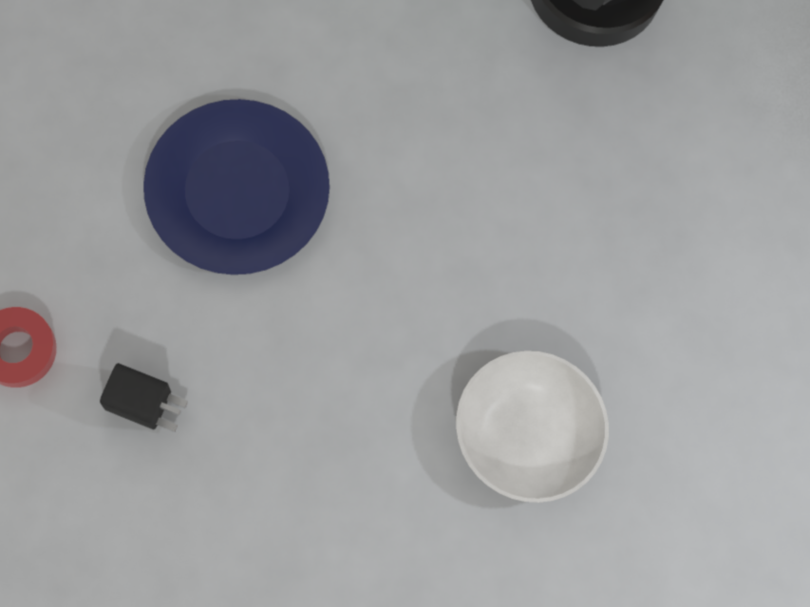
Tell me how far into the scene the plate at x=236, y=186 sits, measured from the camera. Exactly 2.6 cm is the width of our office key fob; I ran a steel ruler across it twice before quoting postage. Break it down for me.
Physical span ≈ 16.4 cm
Edges: (143, 187), (329, 187)
Span in pixels = 329 - 143 = 186 px
Focal length ≈ 1400 px
Depth = focal length · physical span / span in pixels = 1400 · 16.4 / 186 = 123.4 cm
